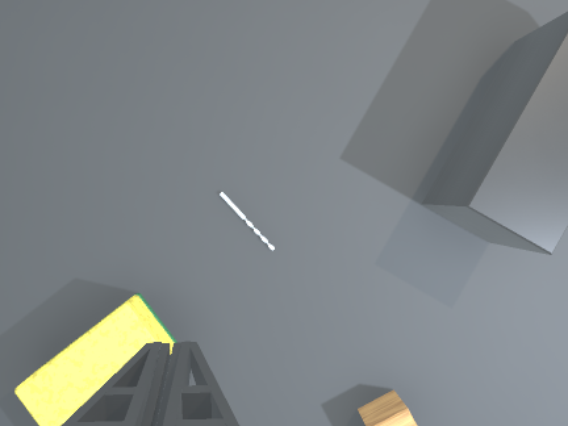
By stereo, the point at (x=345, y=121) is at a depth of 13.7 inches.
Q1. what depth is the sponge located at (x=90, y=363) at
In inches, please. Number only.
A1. 11.8

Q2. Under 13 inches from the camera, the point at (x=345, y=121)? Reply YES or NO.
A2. NO

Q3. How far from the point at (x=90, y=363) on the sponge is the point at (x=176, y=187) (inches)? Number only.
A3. 5.4

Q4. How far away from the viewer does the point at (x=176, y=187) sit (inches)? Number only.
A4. 13.3

